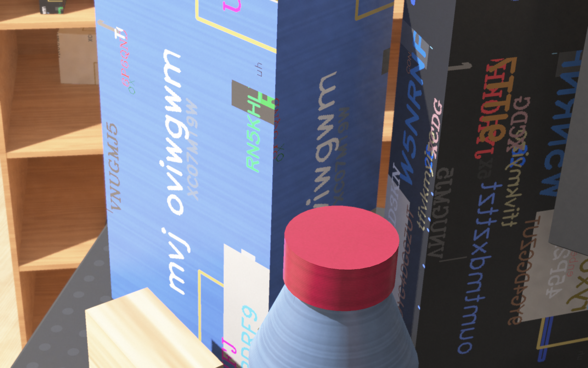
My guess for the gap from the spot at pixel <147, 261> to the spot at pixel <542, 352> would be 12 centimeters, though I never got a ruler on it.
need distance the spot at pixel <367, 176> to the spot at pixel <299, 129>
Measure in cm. 5.3 centimeters
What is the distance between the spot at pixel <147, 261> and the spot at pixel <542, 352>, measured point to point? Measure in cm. 16.1 centimeters
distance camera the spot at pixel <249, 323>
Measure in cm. 41.8 centimeters
